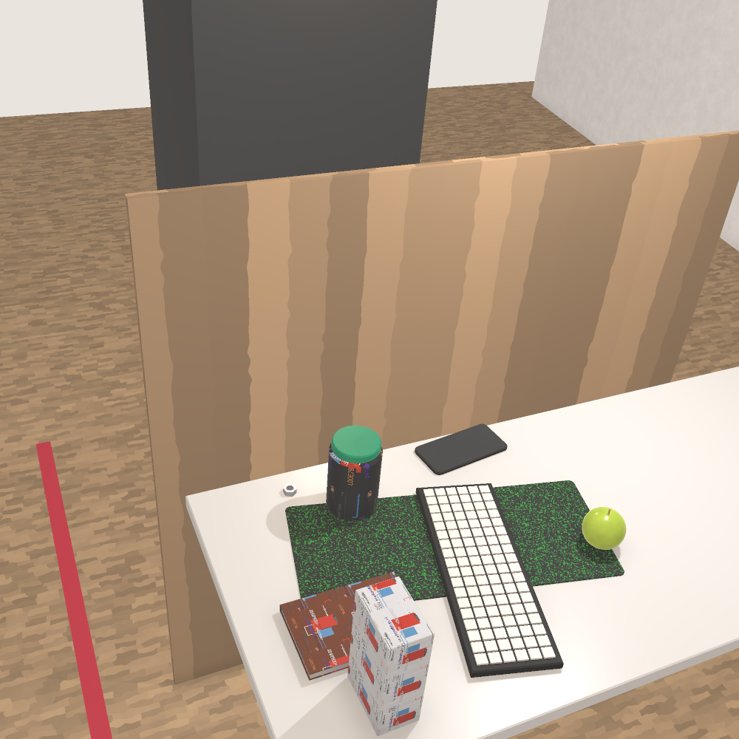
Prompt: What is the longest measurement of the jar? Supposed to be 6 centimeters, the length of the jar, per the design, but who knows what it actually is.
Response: about 15 centimeters

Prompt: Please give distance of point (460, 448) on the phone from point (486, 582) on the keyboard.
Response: about 31 centimeters

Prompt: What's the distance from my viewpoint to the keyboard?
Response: about 127 centimeters

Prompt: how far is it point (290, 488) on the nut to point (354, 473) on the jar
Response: about 16 centimeters

